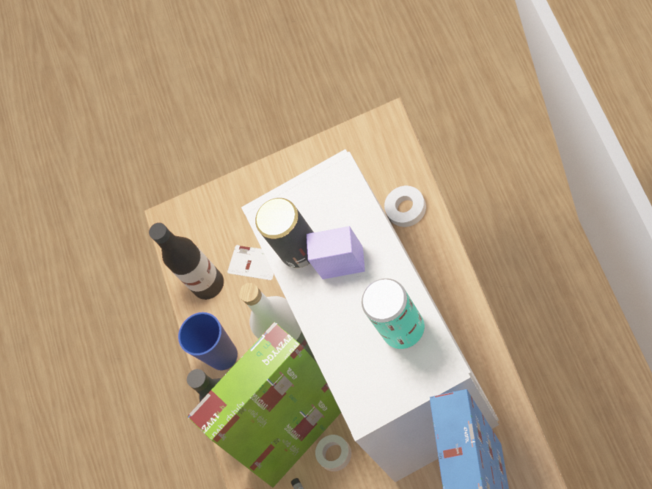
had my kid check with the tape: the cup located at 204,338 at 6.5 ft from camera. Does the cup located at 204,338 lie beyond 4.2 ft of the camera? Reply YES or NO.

YES.

